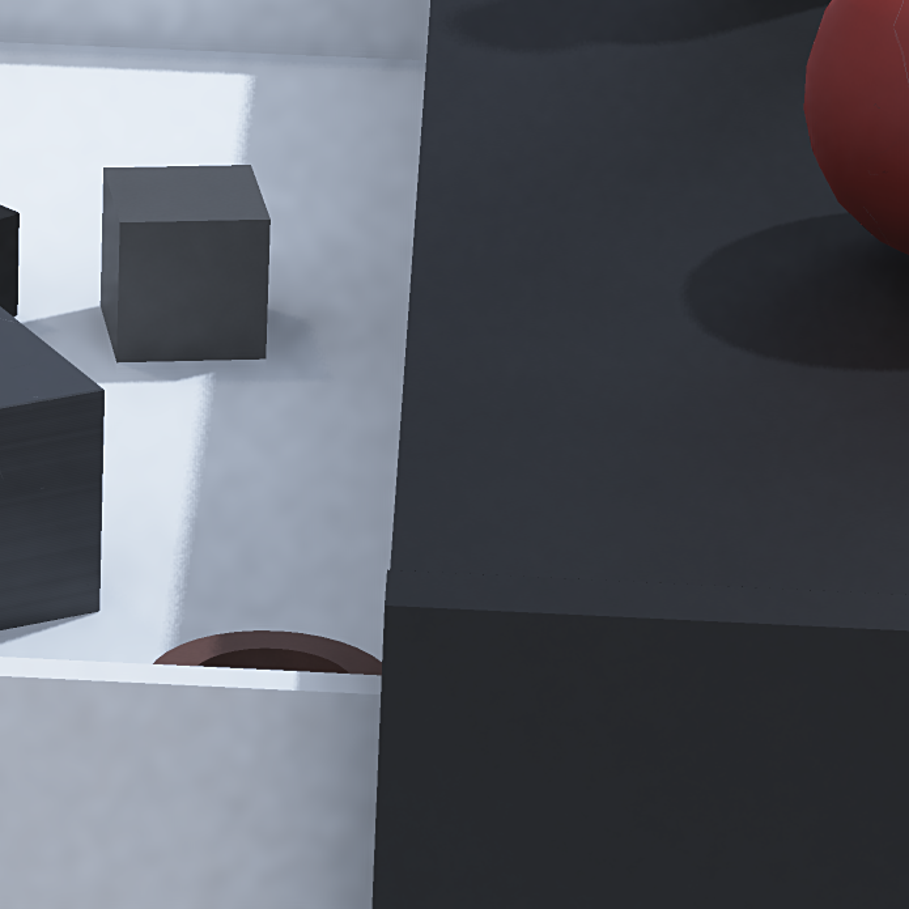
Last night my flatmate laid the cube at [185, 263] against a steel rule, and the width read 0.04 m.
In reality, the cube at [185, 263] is 0.04 m wide.
